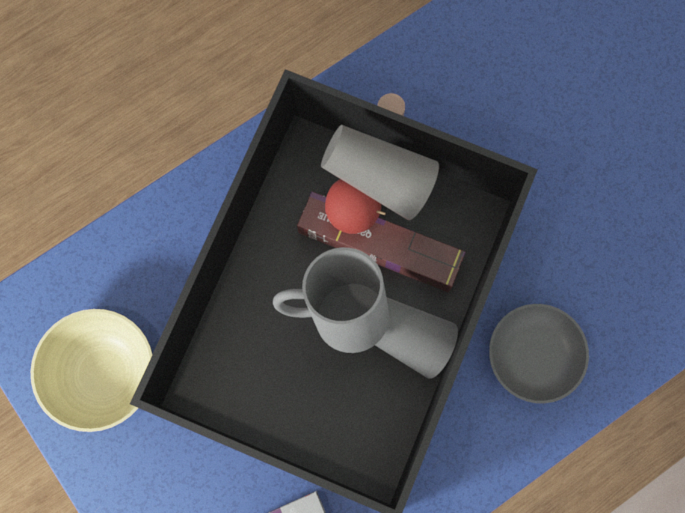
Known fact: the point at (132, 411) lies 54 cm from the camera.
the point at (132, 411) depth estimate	54 cm.
